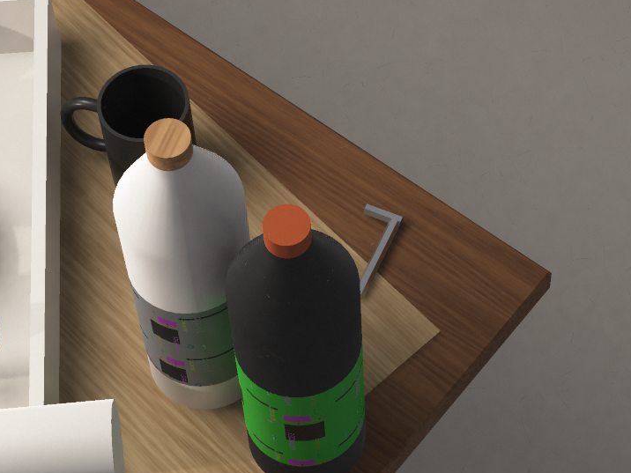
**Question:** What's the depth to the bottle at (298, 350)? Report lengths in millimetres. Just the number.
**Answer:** 1353

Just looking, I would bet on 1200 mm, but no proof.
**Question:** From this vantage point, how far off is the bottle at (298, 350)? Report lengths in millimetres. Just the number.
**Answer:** 1353

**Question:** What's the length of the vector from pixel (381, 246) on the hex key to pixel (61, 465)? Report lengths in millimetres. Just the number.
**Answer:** 567

